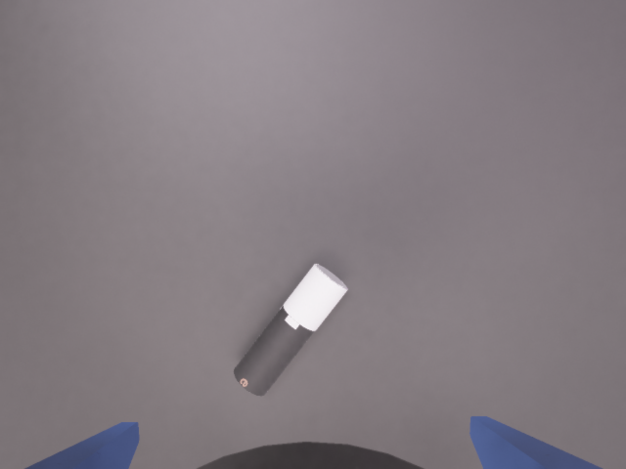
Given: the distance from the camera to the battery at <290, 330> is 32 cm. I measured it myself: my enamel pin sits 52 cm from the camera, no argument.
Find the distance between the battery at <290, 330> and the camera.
32 cm.
